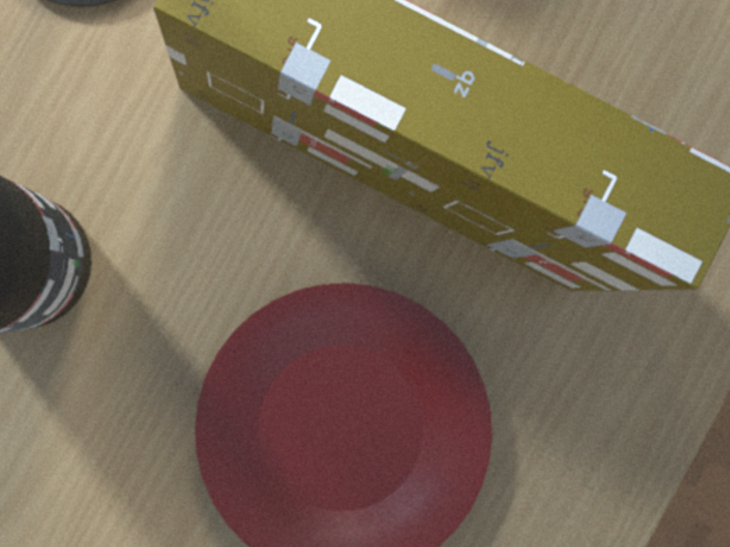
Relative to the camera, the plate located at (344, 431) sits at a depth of 74 centimeters.
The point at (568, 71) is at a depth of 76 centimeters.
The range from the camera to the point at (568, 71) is 76 centimeters.
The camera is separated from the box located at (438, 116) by 54 centimeters.
